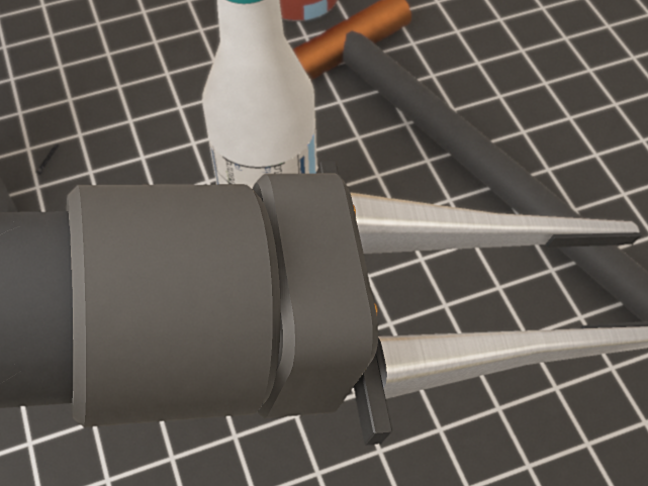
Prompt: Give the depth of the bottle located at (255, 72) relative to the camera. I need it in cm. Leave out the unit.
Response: 46.2

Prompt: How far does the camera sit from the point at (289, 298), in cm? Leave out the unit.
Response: 26.2

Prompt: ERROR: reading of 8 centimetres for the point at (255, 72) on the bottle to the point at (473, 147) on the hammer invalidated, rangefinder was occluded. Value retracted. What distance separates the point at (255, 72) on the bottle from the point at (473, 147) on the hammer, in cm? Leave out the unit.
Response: 21.3

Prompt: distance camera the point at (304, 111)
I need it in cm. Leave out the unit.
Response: 49

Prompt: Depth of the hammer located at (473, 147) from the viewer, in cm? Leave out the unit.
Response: 62.6

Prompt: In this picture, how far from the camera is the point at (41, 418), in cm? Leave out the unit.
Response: 54.6

